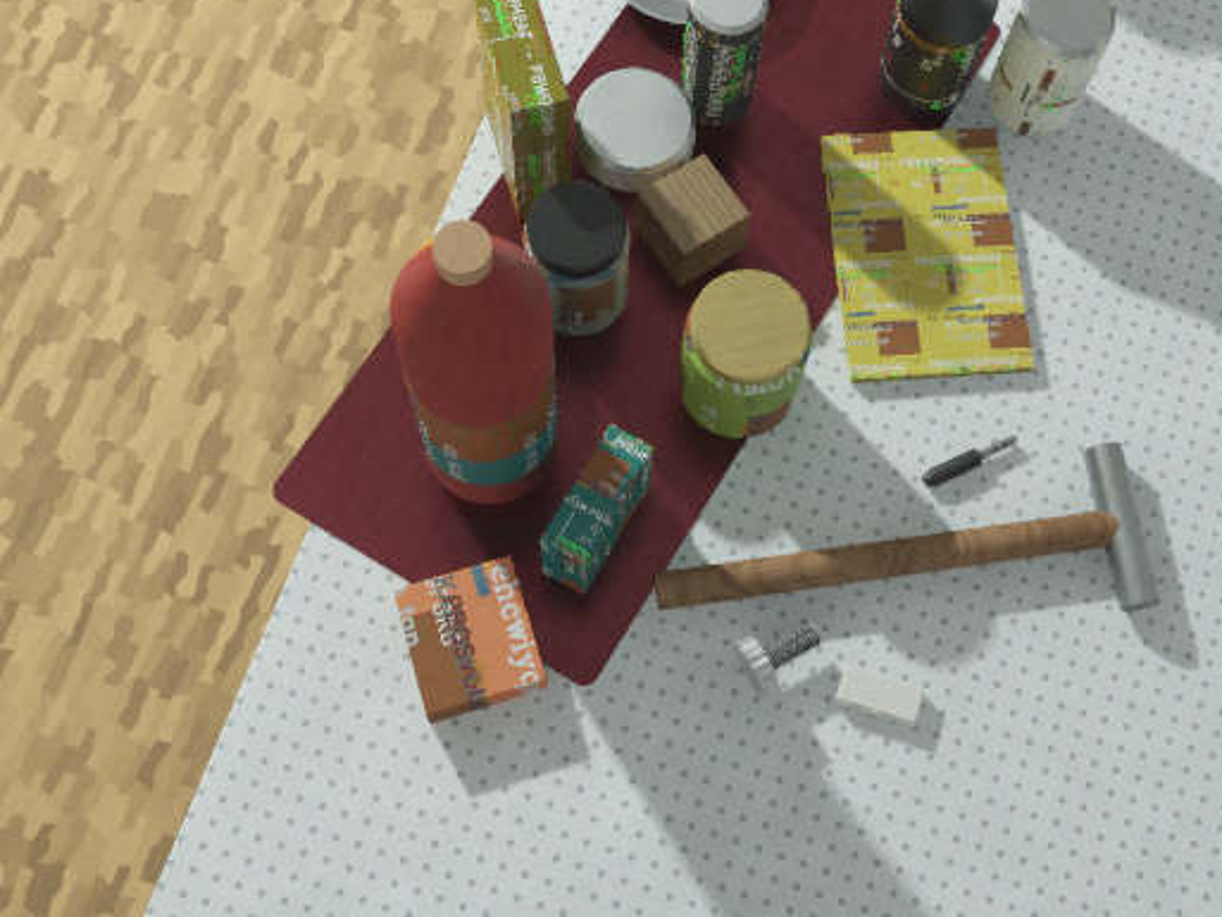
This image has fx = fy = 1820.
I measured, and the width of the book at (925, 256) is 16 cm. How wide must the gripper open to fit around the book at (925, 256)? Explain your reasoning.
Physical size = 16.0 cm, as given
No estimate is needed, so the answer is 16.0 cm.
